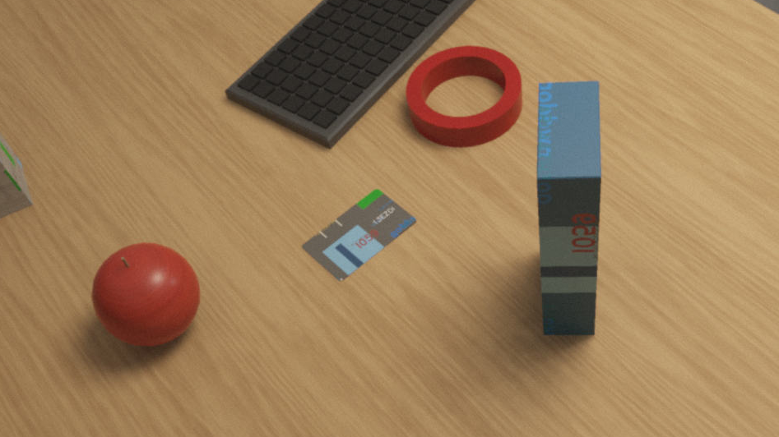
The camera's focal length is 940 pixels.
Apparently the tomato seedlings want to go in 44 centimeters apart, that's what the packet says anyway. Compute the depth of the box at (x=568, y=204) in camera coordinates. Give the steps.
Real span: about 3.8 cm
Edge pixels: (538, 207), (600, 207)
Span in pixels = 600 - 538 = 62 px
Depth = focal length * real span / span in pixels = 940 * 3.8 / 62 = 57.6 cm
